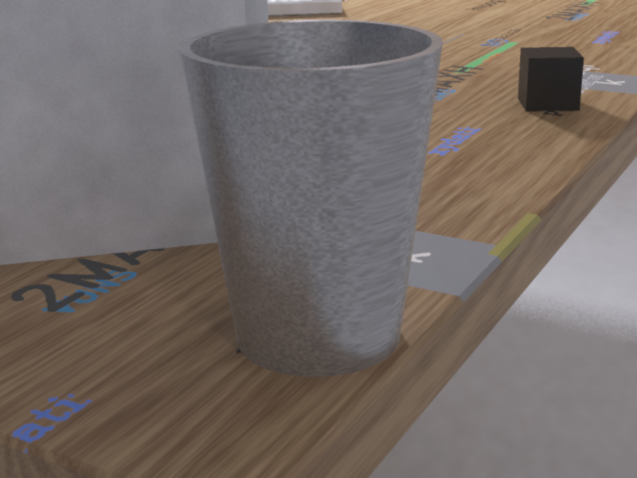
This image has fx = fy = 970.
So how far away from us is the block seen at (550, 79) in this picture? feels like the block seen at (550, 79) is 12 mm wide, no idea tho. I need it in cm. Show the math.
Actual size: about 3.7 cm
Edges: (519, 79), (581, 79)
Apparent size = 581 - 519 = 62 px
Distance from the camera = focal length * actual size / apparent size = 970 * 3.7 / 62 = 57.9 cm
